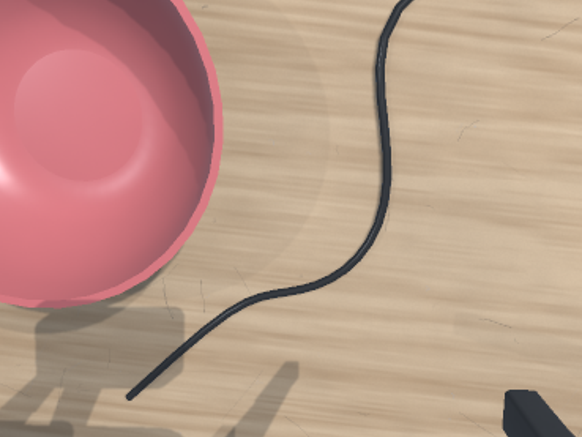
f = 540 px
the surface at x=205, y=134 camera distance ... 7.8 in
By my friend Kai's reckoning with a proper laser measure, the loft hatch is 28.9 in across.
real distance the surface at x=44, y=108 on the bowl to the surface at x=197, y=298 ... 4 in
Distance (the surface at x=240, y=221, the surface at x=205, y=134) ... 1.9 in
